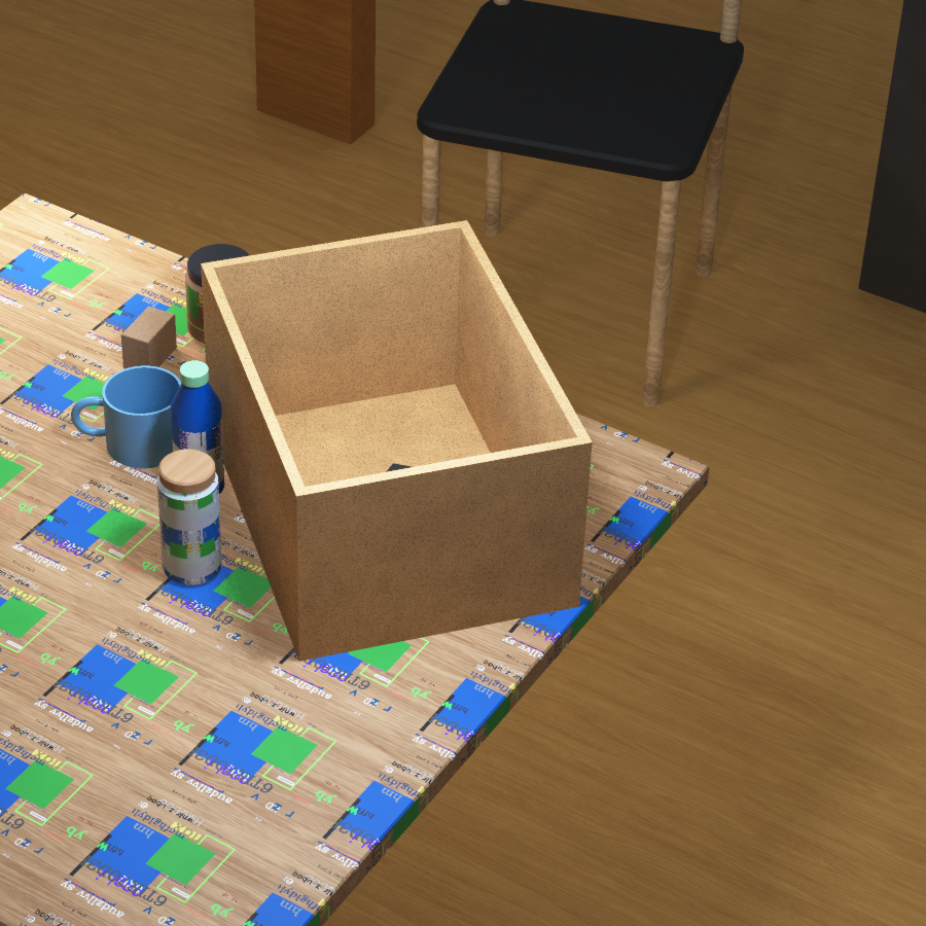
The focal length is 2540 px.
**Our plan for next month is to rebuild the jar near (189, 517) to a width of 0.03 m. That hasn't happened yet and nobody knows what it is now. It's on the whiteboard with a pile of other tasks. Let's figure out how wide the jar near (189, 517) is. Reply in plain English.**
The width of the jar near (189, 517) is 0.06 m.

